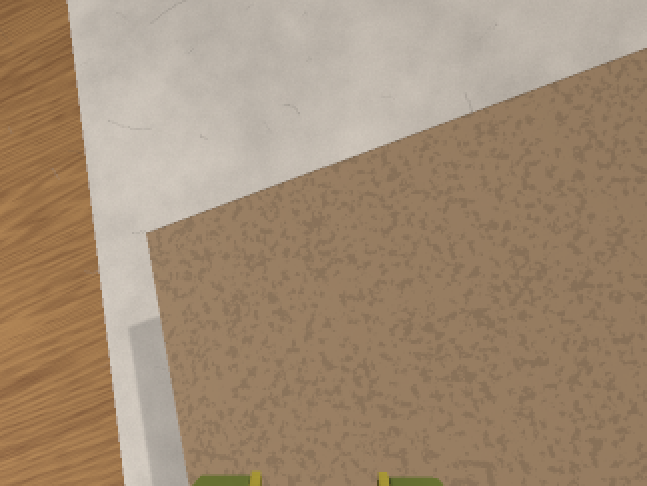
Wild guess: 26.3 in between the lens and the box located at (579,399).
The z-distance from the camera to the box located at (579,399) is 9.3 in.
